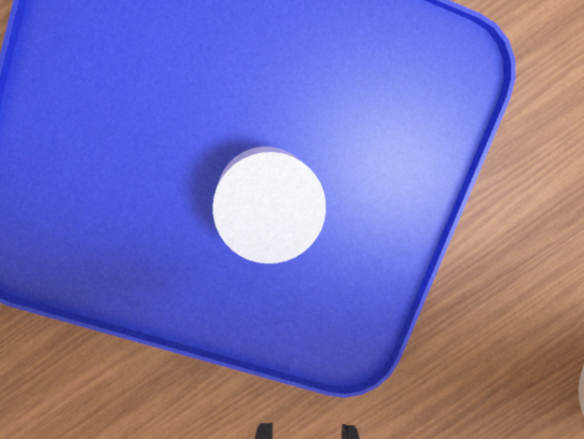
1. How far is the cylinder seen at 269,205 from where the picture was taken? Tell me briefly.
22.2 centimetres, roughly.
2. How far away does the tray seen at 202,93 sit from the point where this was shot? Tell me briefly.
About 24.4 centimetres.
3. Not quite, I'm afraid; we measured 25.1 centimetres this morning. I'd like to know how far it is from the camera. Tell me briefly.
25.1 centimetres.
